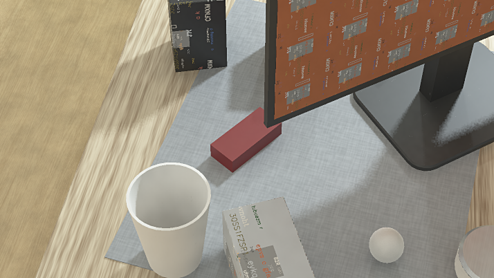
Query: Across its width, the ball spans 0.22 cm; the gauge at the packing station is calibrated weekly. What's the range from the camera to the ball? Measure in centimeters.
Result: 98.6 cm.
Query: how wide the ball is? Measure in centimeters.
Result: About 3.9 cm, going by the photo. Is 0.22 cm a typo?
